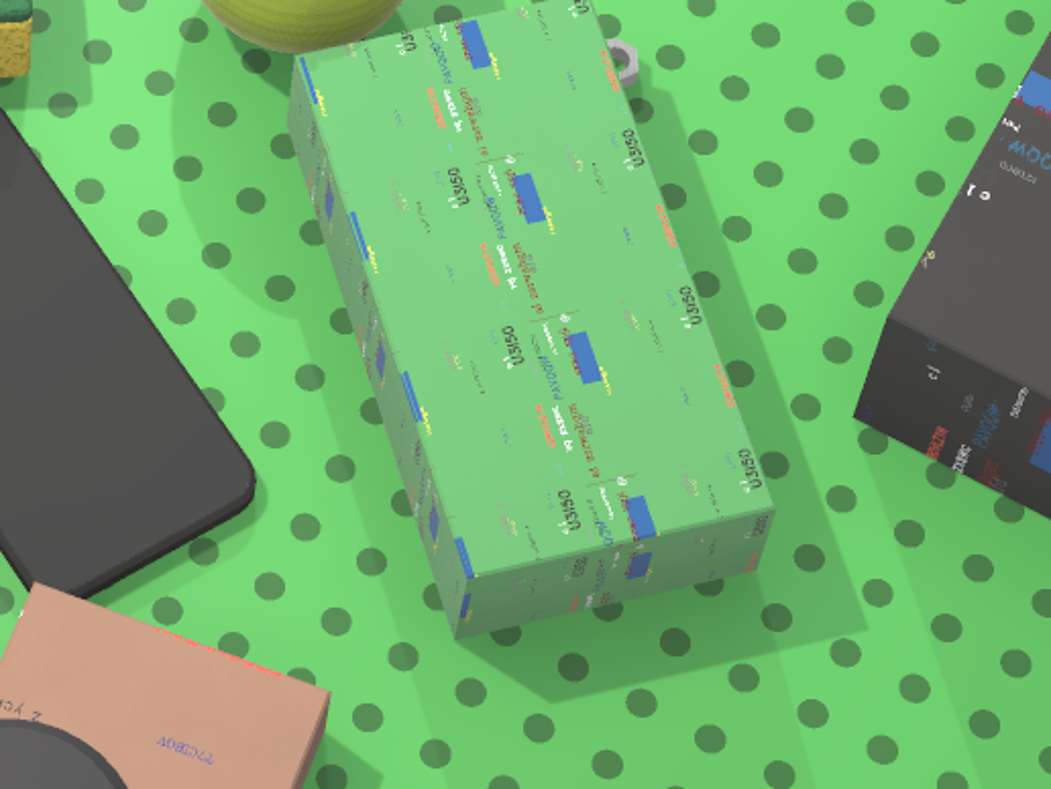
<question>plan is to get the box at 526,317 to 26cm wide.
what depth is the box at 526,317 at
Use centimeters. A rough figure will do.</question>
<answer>144</answer>
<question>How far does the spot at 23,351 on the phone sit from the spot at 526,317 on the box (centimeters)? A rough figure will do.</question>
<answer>14</answer>
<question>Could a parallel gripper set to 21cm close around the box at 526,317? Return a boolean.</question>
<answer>true</answer>
